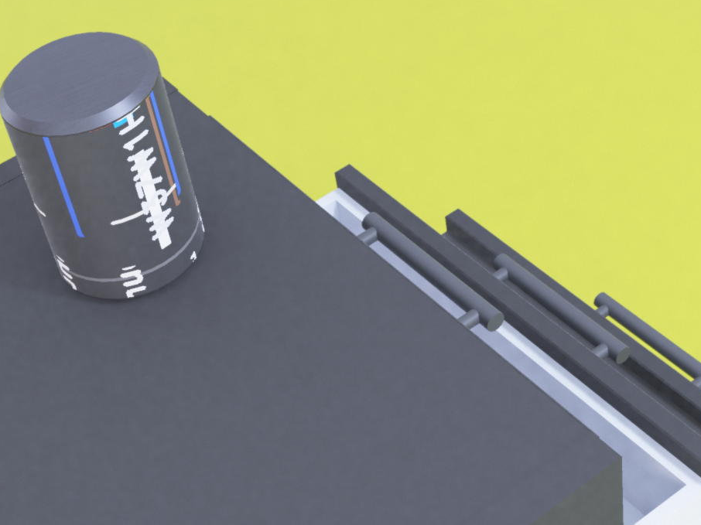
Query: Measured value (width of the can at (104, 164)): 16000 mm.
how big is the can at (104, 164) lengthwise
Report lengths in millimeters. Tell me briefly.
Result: Estimated 126 mm.
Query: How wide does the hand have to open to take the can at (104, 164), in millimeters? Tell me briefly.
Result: Roughly 72 mm. The 16000 mm figure must have the wrong number or unit.
